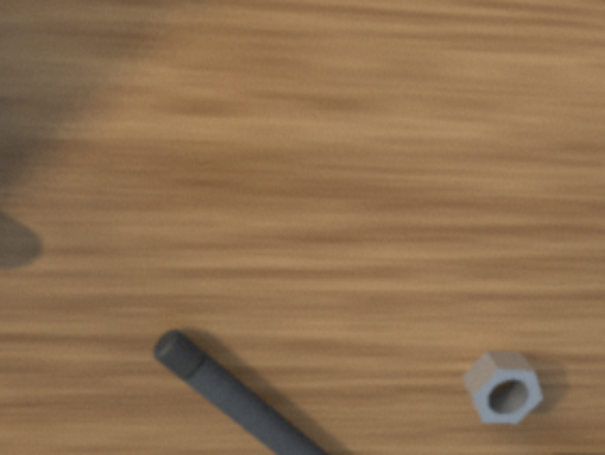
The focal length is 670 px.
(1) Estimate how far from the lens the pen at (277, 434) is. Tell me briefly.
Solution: Maybe 0.194 m.
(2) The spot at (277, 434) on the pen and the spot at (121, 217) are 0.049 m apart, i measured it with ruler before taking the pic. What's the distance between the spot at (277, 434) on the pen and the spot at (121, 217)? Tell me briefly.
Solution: You said it's 0.049 m.
